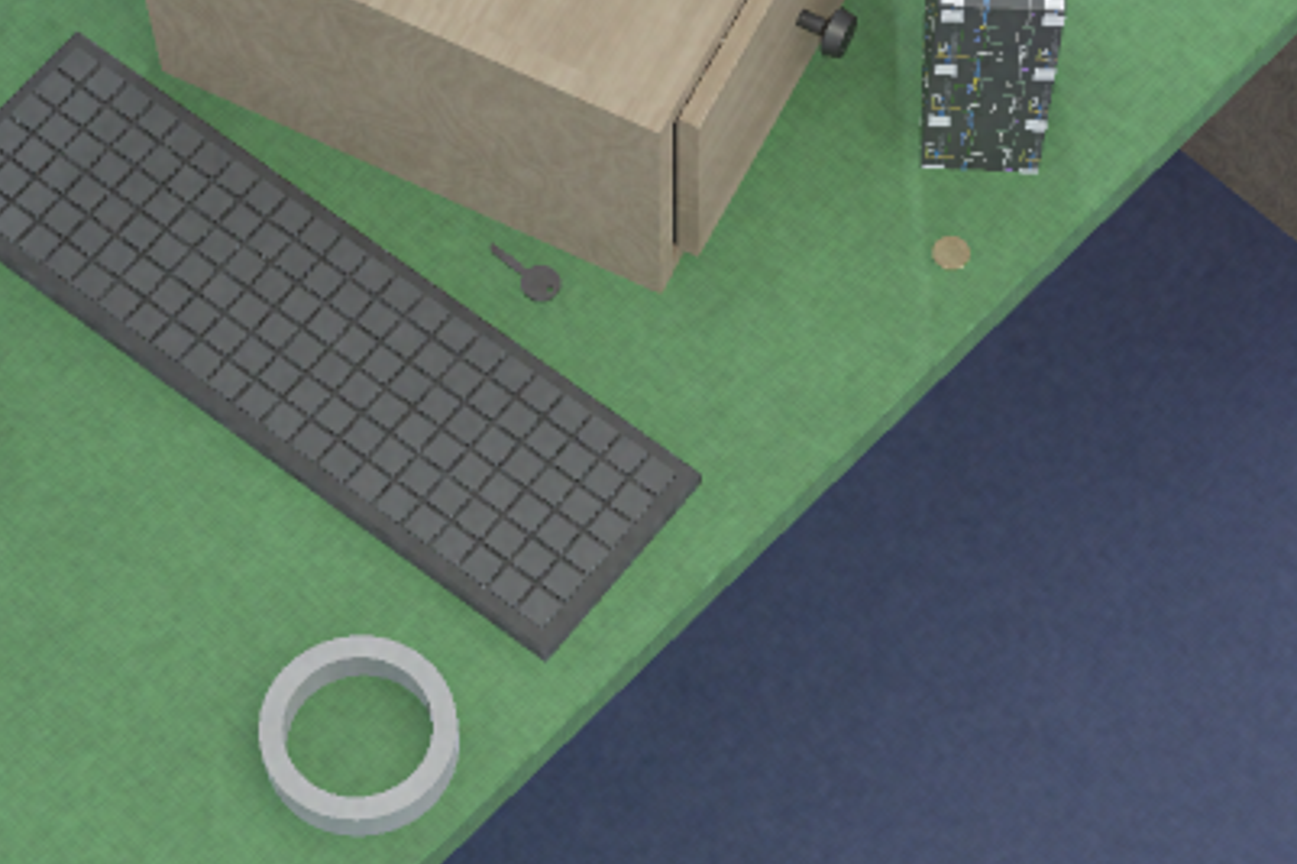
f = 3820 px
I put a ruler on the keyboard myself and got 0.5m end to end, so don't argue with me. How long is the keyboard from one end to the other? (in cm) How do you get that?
Real size = 50.0 cm (given)
There's nothing to calculate: the length is 50.0 cm.
